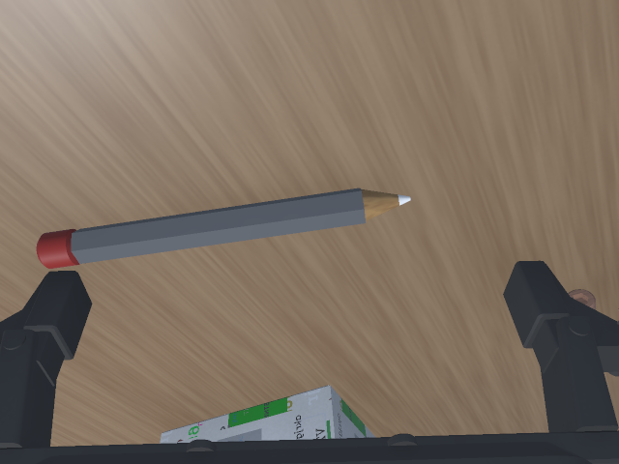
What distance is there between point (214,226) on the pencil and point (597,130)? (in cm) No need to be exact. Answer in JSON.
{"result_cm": 9}
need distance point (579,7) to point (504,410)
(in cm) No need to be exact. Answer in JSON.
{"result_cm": 15}
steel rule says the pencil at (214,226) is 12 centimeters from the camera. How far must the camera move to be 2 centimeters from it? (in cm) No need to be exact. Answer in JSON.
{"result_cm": 10}
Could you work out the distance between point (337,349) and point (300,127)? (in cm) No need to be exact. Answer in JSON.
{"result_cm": 9}
